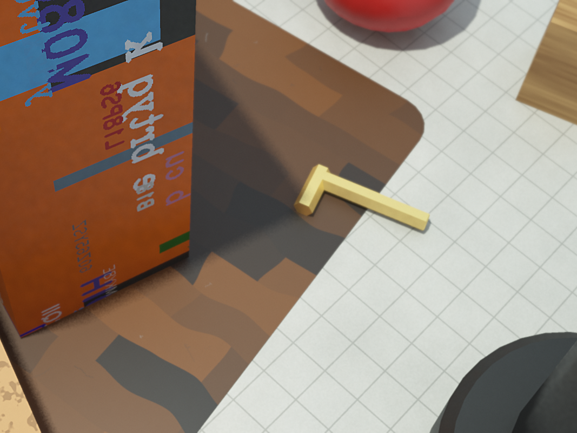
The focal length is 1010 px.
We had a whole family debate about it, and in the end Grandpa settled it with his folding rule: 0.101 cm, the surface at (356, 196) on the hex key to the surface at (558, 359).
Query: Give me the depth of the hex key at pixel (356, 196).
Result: 0.379 meters.
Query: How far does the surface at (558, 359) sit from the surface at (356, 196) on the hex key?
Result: That 0.101 cm doesn't fit this picture. I'd estimate 0.101 meters.
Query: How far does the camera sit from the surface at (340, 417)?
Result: 0.338 meters.
